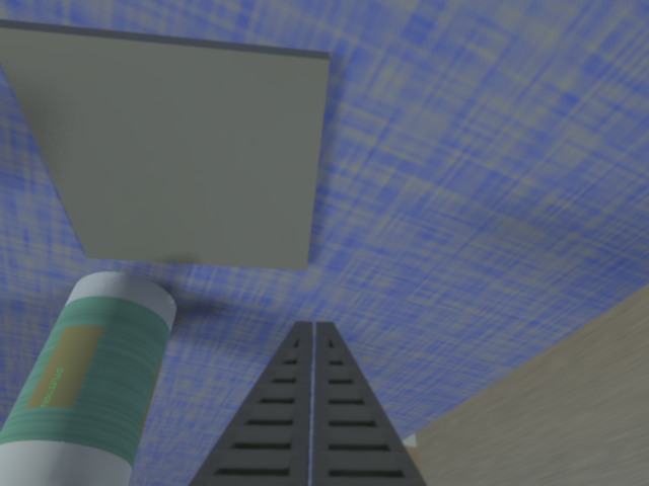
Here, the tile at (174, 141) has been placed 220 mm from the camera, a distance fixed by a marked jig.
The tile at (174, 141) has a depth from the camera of 220 mm.
